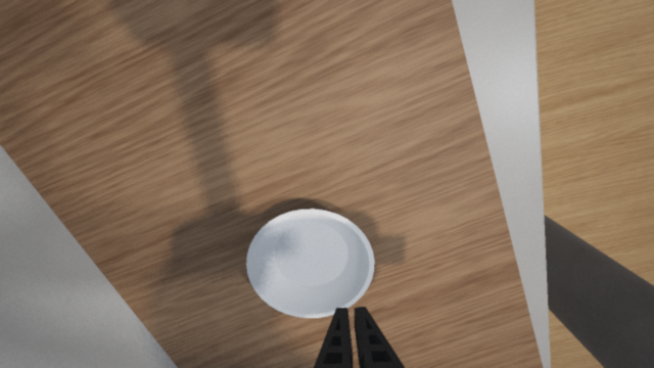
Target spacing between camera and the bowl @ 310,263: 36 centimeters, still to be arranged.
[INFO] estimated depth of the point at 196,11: 16 centimeters
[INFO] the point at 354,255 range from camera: 20 centimeters
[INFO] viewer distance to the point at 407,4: 16 centimeters
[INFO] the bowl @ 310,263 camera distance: 20 centimeters
